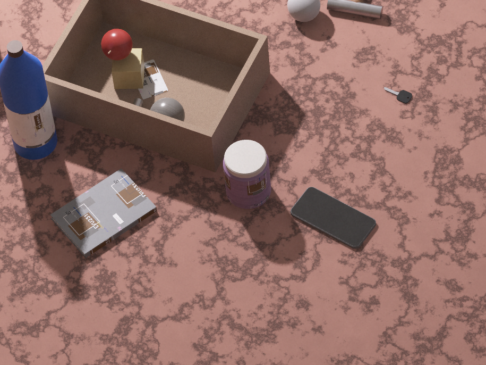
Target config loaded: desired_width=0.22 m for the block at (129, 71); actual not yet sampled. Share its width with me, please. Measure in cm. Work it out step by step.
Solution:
Distance ≈ 491.0 cm
Edge pixels: (112, 68), (144, 68)
Size in pixels = 144 − 112 = 32 px
Focal length ≈ 2480 px
True size = distance × size in pixels / focal length = 491.0 × 32 / 2480 = 6.3 cm
